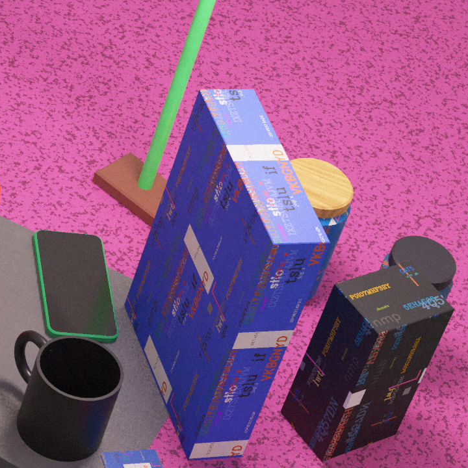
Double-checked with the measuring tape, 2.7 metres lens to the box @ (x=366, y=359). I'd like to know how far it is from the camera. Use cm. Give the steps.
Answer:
Distance from the camera ≈ 270.0 cm, as given
There's nothing to calculate: the depth is 270.0 cm.
